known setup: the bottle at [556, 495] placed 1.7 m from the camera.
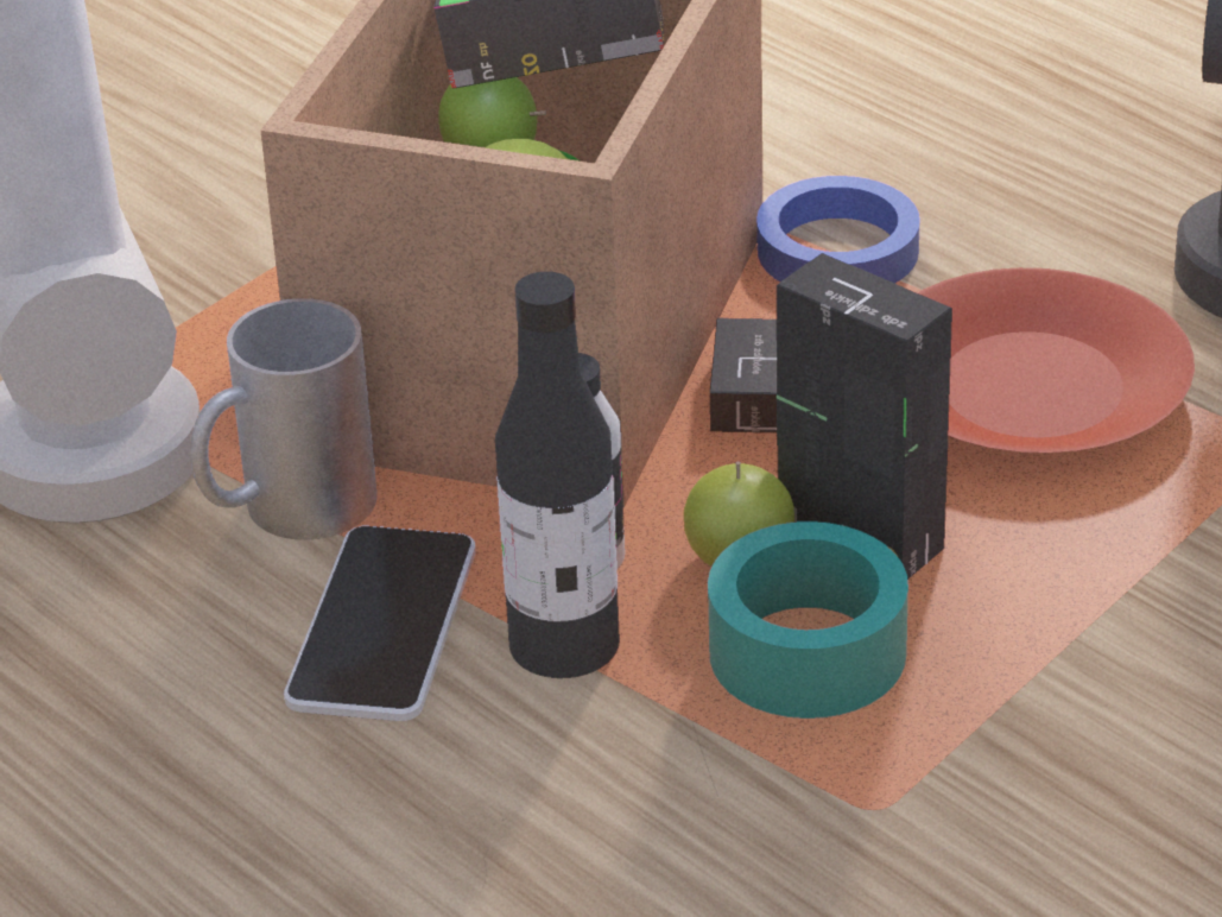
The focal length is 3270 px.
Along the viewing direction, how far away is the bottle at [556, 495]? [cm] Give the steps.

Depth ≈ 170.0 cm (from the question)
So the depth is 170.0 cm.
